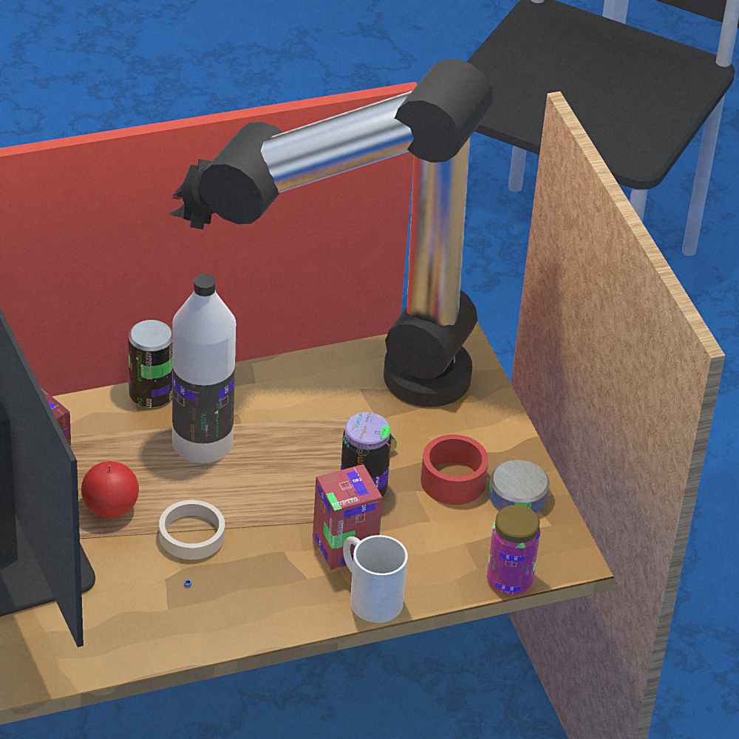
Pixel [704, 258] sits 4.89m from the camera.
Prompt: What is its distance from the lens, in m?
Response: 4.89m from the camera.

